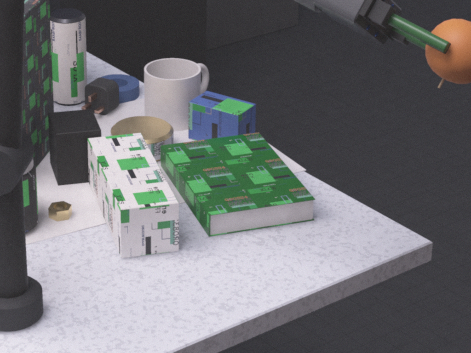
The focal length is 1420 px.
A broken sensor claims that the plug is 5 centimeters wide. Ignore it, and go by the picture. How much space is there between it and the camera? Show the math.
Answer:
Real span ≈ 4.9 cm
Edges: (84, 93), (118, 99)
Span in pixels = √((118 − 84)² + (99 − 93)²) = 35 px
Depth = focal length × real span ÷ span in pixels = 1420 × 4.9 ÷ 35 = 198.8 cm
